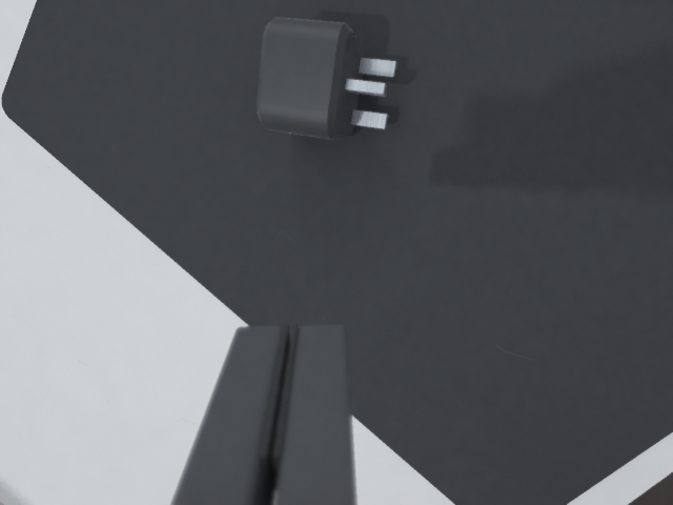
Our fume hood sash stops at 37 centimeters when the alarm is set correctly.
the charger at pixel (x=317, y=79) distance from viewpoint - 16 centimeters
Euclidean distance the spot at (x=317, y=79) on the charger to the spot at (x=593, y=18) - 12 centimeters
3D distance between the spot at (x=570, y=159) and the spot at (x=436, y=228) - 6 centimeters
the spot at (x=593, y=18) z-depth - 16 centimeters
